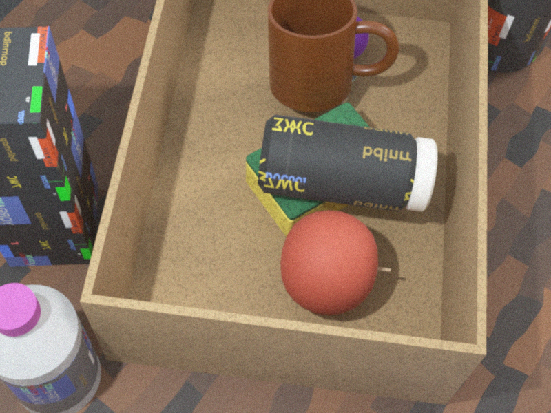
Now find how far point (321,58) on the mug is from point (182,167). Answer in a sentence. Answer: My estimate is 154 millimeters.
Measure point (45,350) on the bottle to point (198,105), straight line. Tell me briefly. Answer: Approximately 299 millimeters.
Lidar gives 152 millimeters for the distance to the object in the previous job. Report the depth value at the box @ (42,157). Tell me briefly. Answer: 529 millimeters or so.
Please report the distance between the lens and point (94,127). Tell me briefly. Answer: Roughly 737 millimeters.
